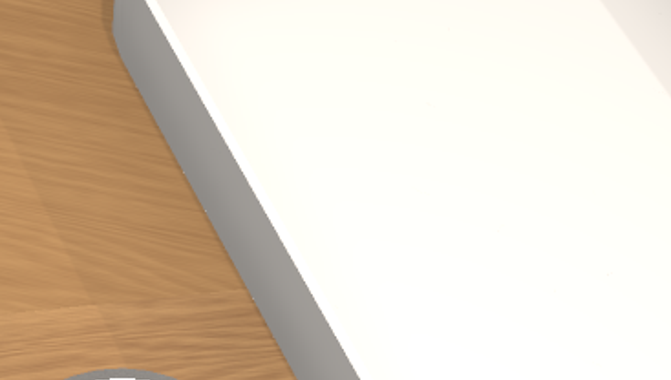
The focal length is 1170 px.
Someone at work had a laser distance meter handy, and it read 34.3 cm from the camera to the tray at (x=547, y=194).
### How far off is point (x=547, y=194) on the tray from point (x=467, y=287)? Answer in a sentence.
I get 4 cm.

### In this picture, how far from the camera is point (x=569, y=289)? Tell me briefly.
Depth: 33 cm.

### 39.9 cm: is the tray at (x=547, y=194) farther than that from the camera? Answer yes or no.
no

